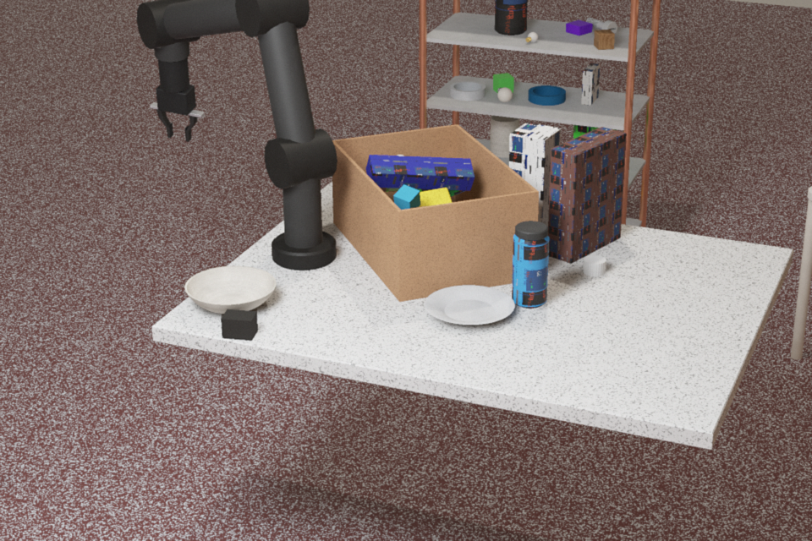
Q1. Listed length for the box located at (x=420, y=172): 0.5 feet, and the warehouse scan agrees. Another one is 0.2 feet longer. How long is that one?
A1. 0.7 feet

